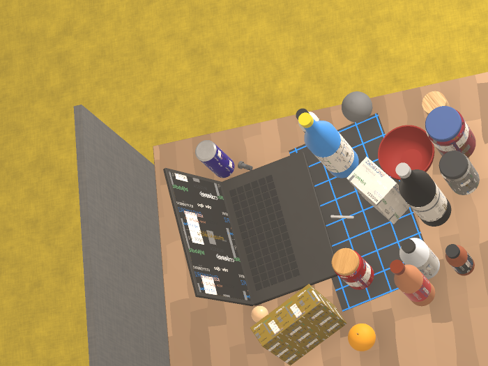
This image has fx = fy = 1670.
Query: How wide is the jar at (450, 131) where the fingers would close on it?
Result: roughly 0.3 ft
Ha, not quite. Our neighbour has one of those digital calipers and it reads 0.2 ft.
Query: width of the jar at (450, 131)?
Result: 0.2 ft
